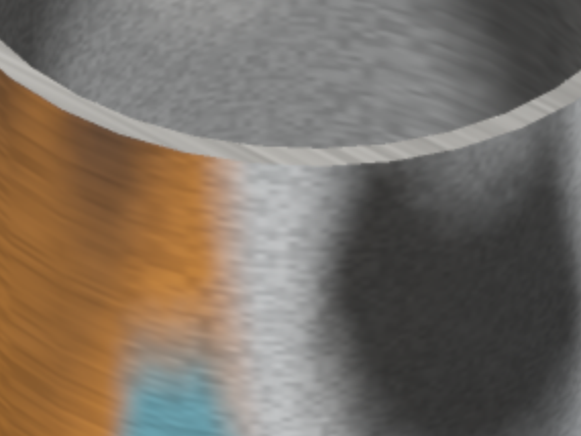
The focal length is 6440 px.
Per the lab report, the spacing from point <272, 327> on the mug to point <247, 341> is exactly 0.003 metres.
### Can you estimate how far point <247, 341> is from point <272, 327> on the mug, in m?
0.003 metres

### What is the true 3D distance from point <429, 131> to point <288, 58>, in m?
0.017 metres

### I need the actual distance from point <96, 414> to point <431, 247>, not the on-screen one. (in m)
0.04 metres

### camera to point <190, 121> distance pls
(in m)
0.684 metres

